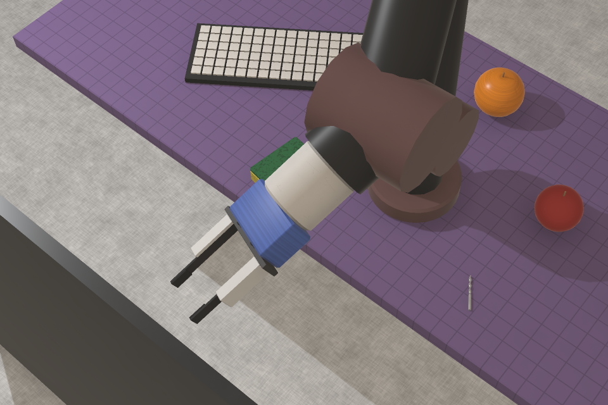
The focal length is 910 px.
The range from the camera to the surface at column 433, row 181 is 1.35 meters.
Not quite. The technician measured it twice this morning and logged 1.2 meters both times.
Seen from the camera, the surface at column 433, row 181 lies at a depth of 1.2 meters.
